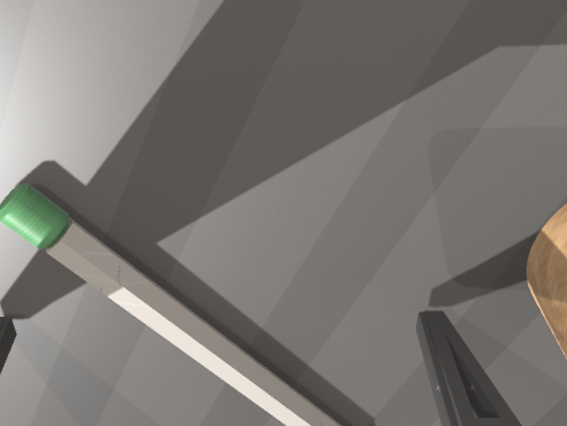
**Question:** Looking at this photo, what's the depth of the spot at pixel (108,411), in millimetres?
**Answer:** Approx. 138 millimetres.

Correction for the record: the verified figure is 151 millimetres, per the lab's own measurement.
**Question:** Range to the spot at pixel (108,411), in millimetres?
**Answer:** 151 millimetres.

